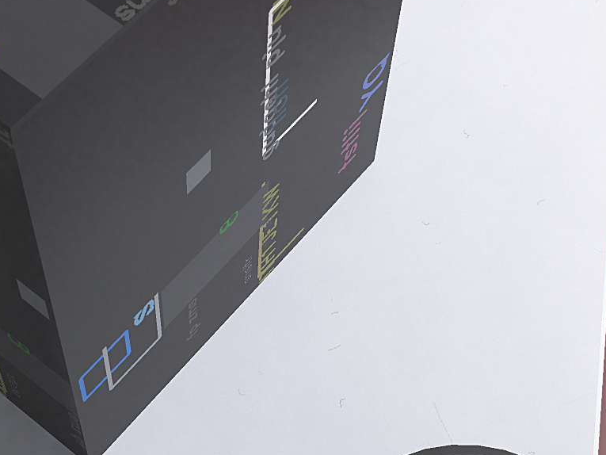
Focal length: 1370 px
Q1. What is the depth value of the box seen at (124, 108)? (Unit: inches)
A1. about 12.7 inches

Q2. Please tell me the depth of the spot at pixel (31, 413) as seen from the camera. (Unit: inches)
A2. about 18.2 inches

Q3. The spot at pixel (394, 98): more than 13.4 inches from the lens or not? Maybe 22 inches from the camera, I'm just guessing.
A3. yes

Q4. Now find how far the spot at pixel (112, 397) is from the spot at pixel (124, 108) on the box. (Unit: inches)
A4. about 5.6 inches

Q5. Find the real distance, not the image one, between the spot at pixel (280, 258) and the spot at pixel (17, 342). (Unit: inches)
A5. about 4.8 inches

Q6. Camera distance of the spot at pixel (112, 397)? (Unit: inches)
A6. about 17.2 inches

